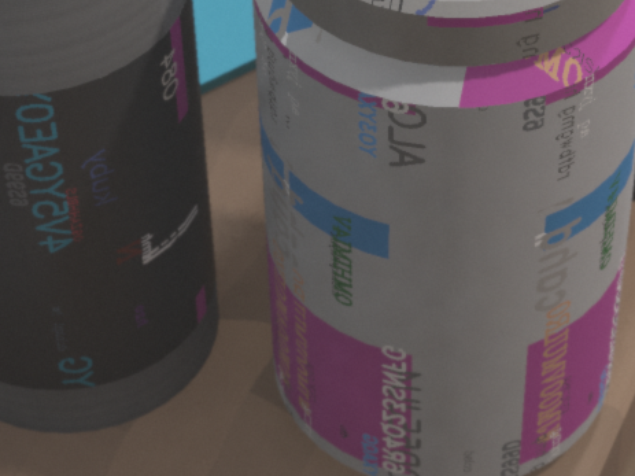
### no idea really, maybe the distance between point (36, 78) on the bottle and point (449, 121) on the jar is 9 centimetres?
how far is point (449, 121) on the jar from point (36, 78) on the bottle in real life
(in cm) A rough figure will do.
8 centimetres

